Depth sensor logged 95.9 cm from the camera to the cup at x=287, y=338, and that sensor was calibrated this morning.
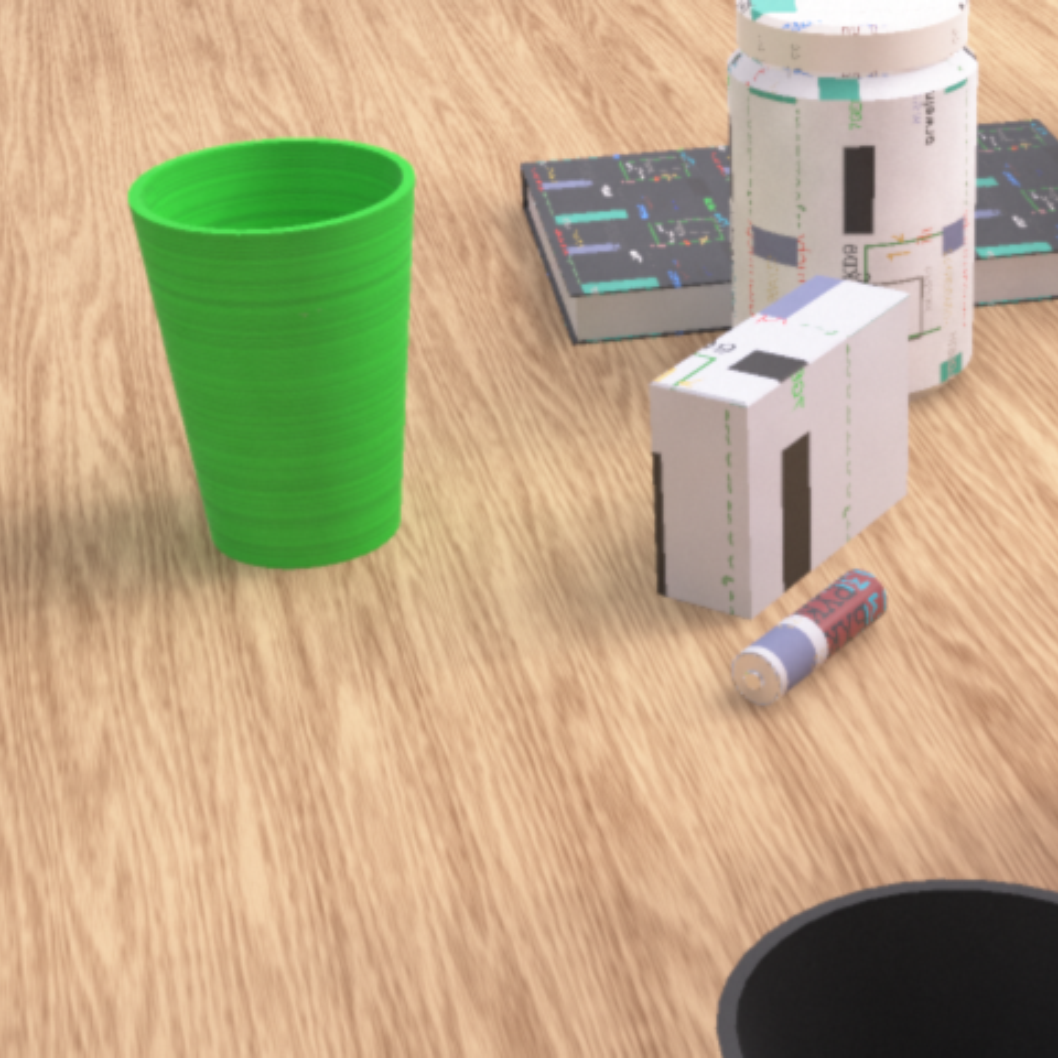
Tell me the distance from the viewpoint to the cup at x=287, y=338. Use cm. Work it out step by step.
Distance from the camera: about 95.9 cm, as given
Answer: 95.9 cm
